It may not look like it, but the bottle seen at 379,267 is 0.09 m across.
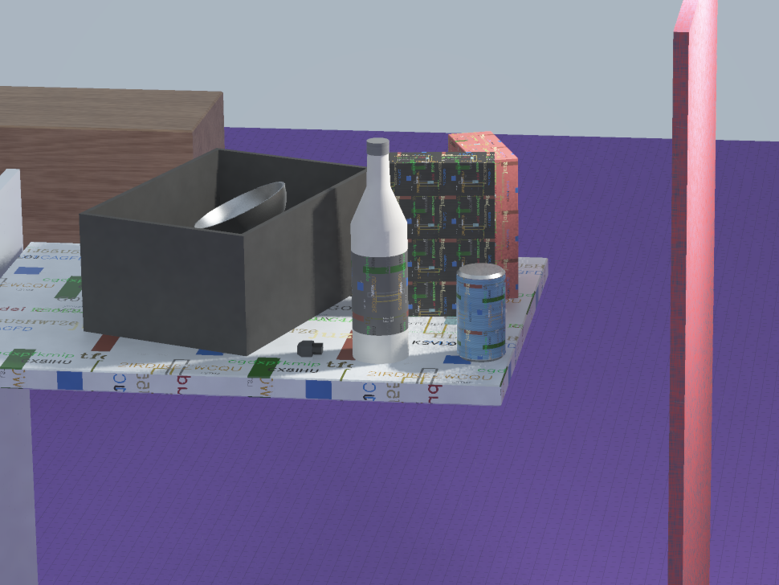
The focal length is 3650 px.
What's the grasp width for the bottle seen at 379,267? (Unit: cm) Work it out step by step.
Real span = 9.0 cm (given)
So the width is 9.0 cm.
